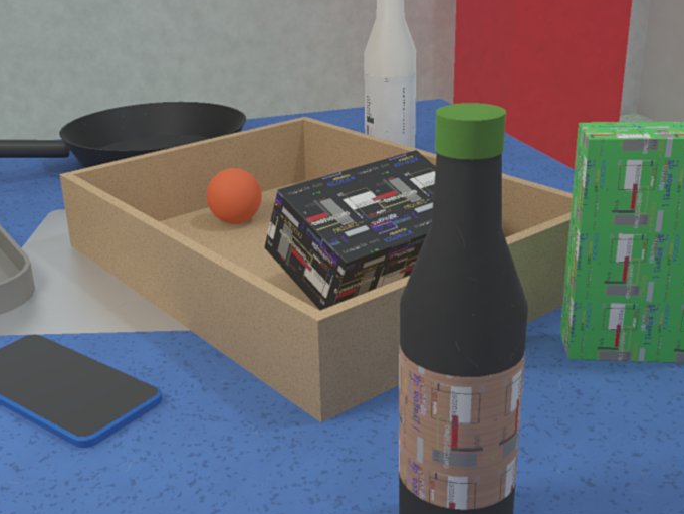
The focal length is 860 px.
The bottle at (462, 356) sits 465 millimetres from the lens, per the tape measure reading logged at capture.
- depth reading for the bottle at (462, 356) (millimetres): 465
